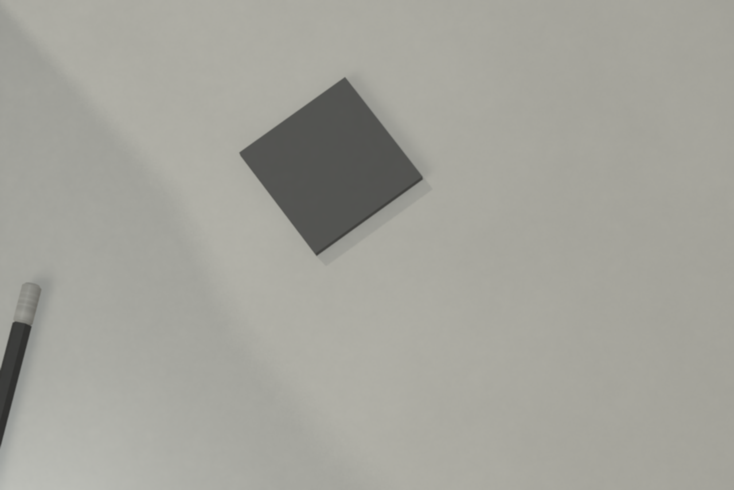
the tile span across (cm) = 4.7
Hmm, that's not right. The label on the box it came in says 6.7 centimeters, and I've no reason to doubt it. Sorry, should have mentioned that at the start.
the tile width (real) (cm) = 6.7
